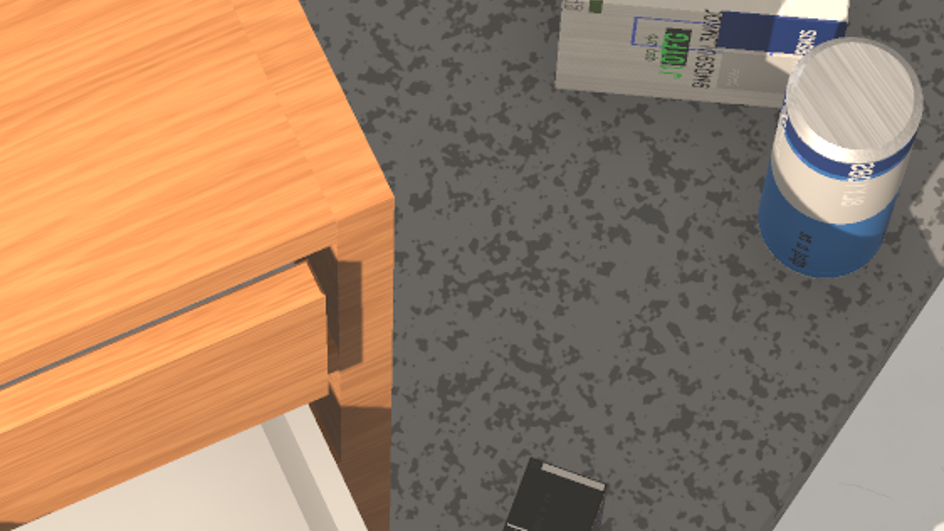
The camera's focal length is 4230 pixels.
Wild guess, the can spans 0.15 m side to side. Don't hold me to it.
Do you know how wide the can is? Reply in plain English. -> The can: about 0.05 m.
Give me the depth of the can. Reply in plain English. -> It's roughly 1.62 m from the lens.
